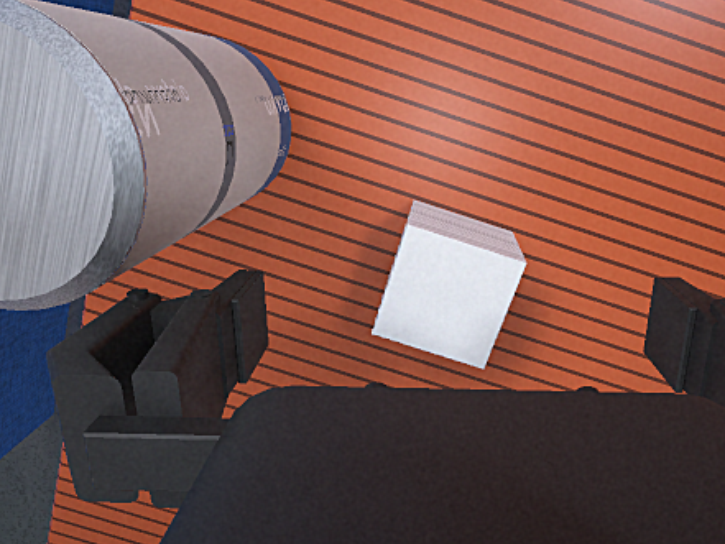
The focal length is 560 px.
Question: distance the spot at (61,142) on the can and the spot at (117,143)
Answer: Estimated: 1 cm.

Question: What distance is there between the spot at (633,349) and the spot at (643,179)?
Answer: ~8 cm

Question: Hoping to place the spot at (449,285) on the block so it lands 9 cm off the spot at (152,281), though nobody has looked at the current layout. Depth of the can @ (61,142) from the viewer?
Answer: Estimated at 11 cm.

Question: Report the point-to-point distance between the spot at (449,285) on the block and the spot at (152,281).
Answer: roughly 14 cm

